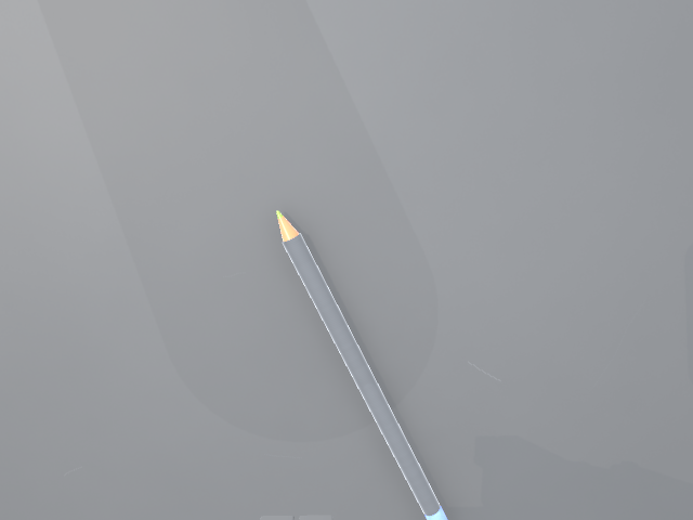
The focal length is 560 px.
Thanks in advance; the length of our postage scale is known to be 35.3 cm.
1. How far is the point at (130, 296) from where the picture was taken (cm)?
Maybe 20 cm.
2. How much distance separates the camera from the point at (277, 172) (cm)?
I'd say 19 cm.
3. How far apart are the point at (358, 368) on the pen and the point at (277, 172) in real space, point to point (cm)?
Roughly 7.4 cm in a straight line.
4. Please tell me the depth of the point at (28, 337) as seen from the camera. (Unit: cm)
I'd estimate 20.3 cm.
